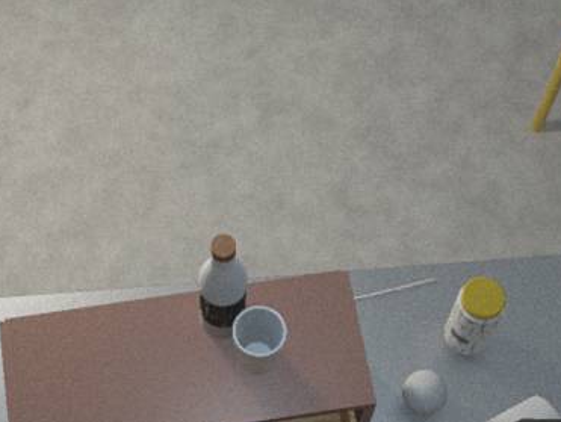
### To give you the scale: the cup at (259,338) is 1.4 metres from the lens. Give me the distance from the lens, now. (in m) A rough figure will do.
1.4 metres

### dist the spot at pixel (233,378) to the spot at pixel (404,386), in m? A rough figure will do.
approx. 0.3 metres

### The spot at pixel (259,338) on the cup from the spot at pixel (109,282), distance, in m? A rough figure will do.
approx. 1 metre

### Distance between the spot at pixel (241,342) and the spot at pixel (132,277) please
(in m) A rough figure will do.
approx. 1 metre

